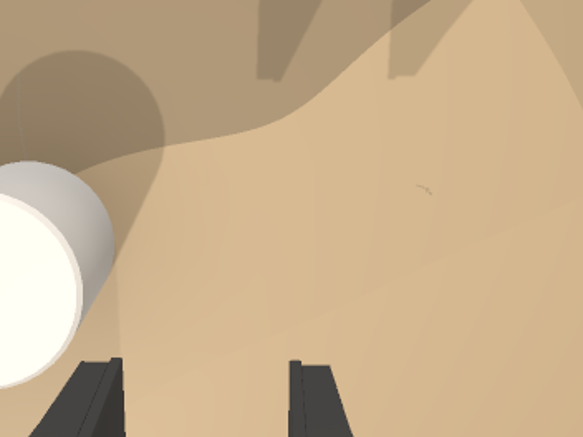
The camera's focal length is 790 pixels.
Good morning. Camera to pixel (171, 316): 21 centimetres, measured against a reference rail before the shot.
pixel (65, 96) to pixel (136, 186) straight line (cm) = 2.9
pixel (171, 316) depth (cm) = 21
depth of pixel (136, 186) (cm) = 20.2
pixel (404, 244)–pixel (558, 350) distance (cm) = 5.1
